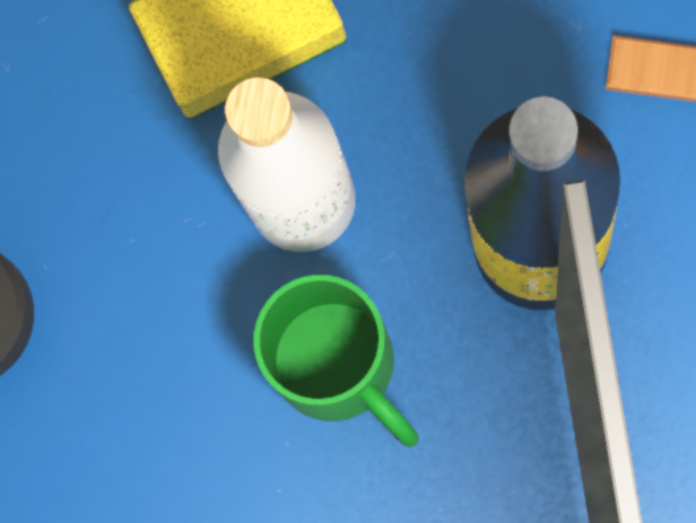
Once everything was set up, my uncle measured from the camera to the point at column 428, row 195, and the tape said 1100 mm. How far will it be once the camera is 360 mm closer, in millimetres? 740
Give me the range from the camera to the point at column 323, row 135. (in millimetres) 985
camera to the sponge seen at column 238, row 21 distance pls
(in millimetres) 1086
